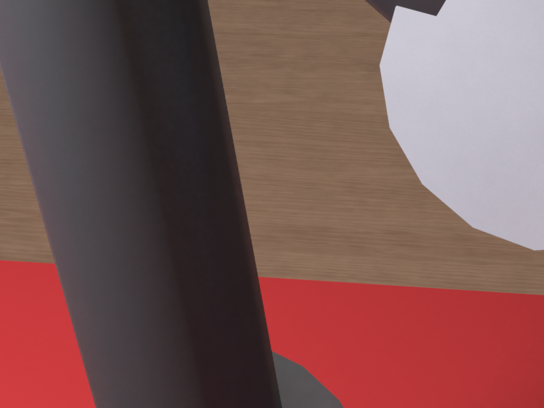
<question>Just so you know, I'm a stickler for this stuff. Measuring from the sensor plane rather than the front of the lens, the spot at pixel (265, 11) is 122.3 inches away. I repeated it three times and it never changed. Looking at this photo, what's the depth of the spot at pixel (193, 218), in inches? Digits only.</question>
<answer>16.6</answer>
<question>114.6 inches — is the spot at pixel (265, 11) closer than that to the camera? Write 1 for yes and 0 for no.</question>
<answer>0</answer>
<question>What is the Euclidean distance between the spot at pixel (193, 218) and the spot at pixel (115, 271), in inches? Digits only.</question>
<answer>1.5</answer>
